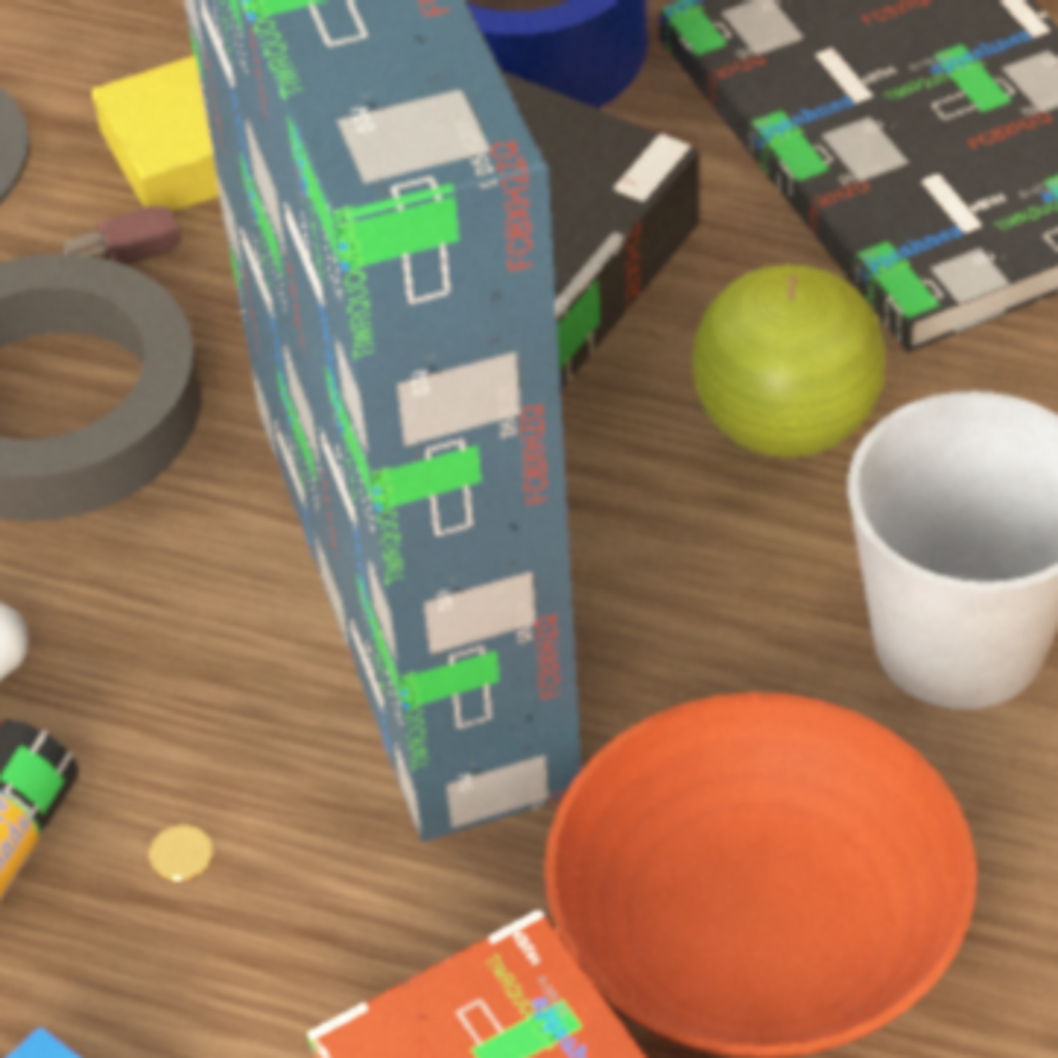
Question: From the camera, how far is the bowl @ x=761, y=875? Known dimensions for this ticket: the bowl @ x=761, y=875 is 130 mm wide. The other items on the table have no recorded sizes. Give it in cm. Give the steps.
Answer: Real size ≈ 13.0 cm (your figure)
Edge pixels: (547, 875), (974, 875)
Size in pixels = 974 - 547 = 427 px
Focal length ≈ 2810 px
Depth = focal length · real size / size in pixels = 2810 · 13.0 / 427 = 85.6 cm
